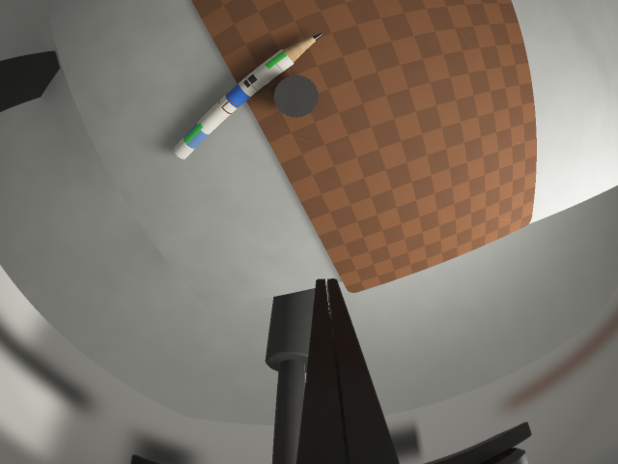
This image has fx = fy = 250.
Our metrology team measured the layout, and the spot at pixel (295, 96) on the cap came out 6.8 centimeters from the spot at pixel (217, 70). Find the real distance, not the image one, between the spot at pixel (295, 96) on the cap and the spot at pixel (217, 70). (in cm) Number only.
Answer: 6.8
